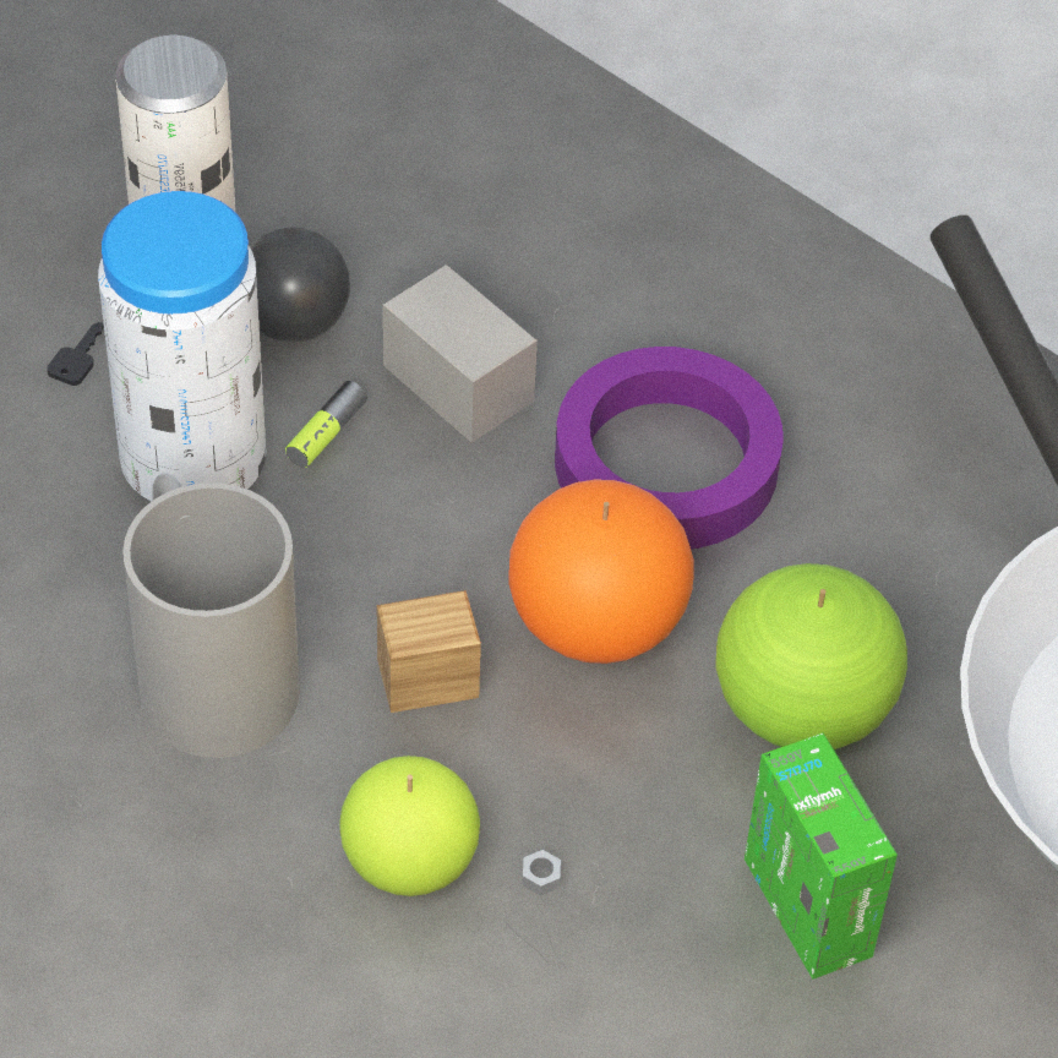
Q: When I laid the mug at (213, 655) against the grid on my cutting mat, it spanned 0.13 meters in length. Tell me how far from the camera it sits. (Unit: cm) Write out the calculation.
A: Physical size = 13.0 cm, as given
Edges: (204, 484), (217, 757)
Apparent size = √((217 − 204)² + (757 − 484)²) = 273 px
Focal length ≈ 3020 px
Distance = focal length × physical size ÷ apparent size = 3020 × 13.0 ÷ 273 = 143.8 cm
